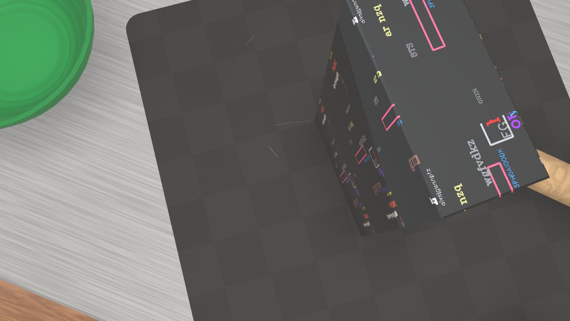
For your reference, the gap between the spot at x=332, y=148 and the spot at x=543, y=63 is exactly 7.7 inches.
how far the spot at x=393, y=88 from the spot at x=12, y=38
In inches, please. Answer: 13.4
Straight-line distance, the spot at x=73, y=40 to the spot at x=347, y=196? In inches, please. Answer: 9.9
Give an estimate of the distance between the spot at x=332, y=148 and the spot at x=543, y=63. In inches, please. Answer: 7.7
